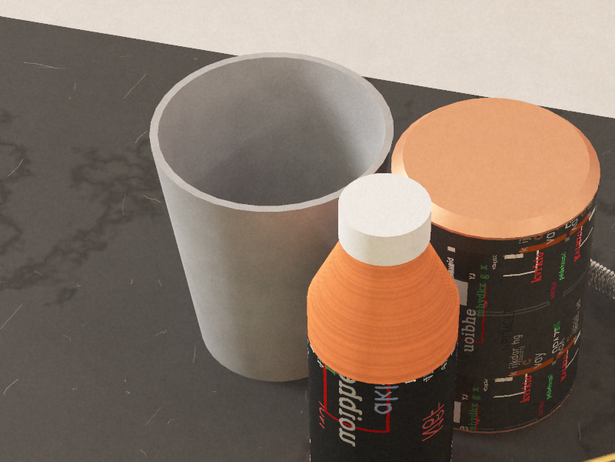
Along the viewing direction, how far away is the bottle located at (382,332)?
0.63 m
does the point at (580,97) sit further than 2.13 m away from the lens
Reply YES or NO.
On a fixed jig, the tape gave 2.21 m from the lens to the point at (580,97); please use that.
YES
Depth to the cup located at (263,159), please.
0.84 m
